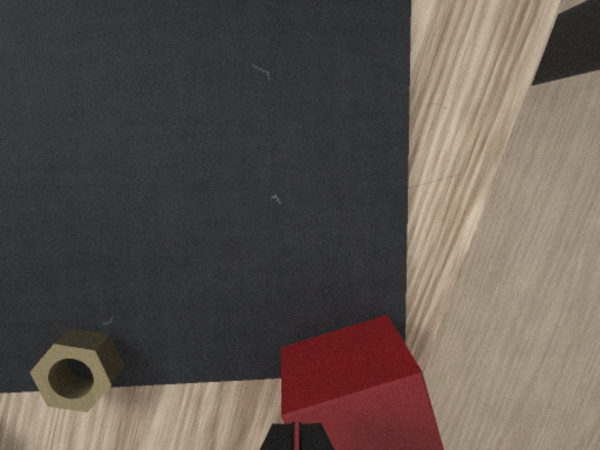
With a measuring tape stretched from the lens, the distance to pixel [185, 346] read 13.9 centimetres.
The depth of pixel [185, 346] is 13.9 centimetres.
